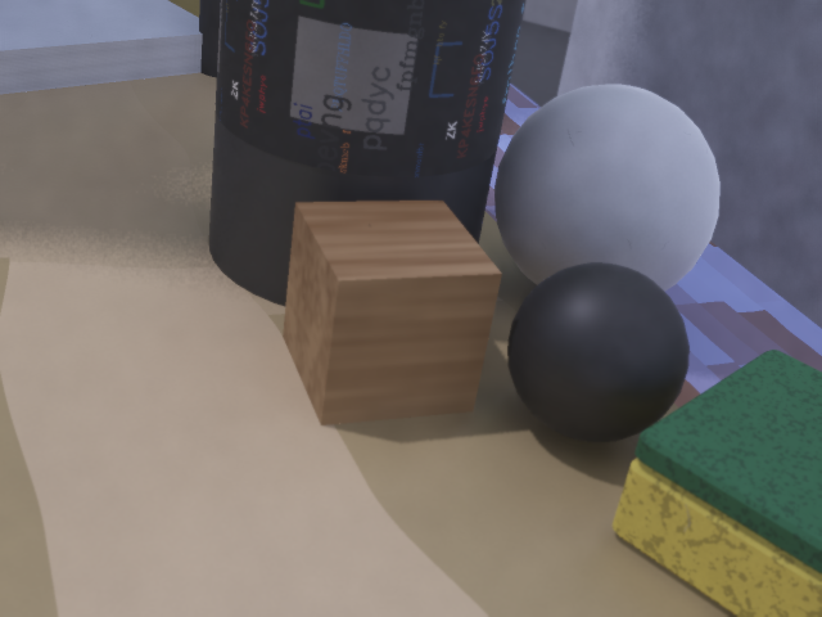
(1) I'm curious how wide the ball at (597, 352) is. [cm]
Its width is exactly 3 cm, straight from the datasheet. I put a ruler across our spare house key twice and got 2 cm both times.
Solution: 3 cm
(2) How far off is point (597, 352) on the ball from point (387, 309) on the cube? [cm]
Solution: 3.5 cm
